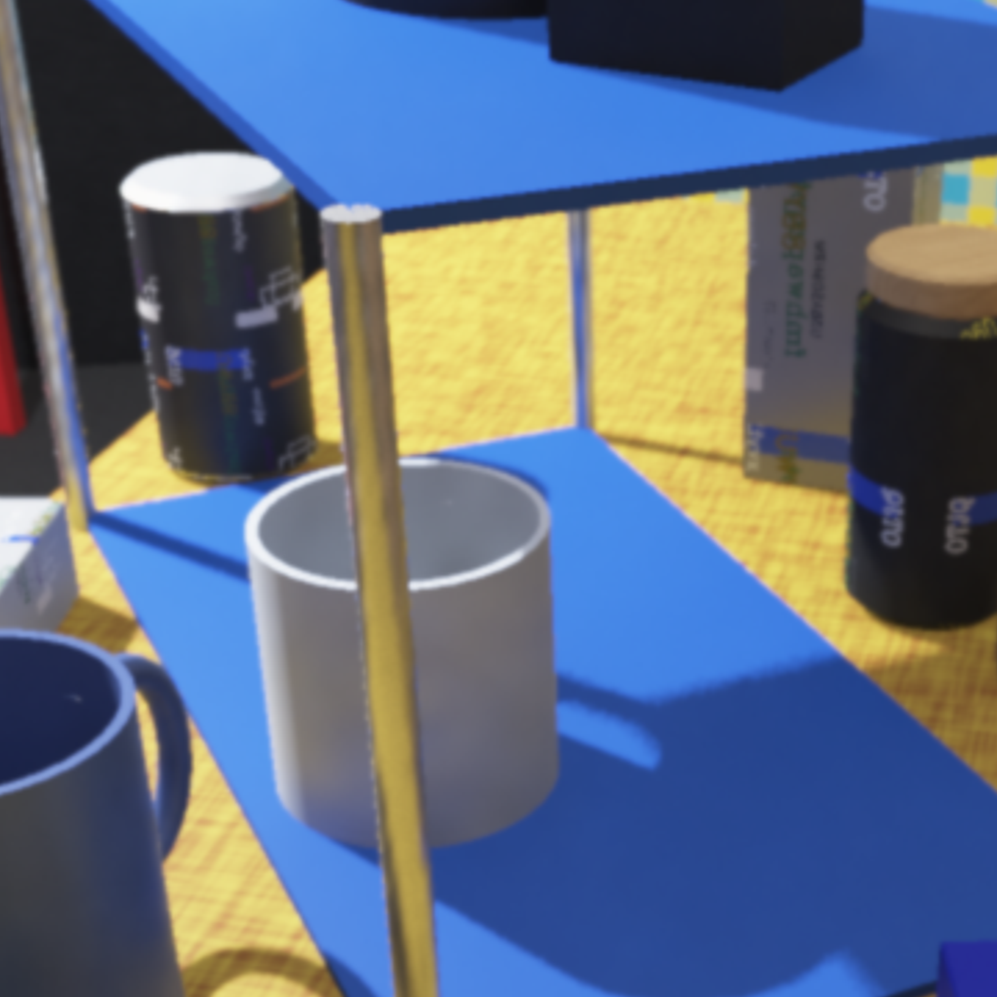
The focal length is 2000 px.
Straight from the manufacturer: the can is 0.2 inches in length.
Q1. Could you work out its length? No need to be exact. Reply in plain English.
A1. About 5 inches, going by the photo. Is 0.2 inches a typo?

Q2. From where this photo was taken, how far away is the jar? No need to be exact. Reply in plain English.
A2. Its depth is about 27 inches.

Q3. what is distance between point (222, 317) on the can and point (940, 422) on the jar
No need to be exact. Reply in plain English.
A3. 12 inches

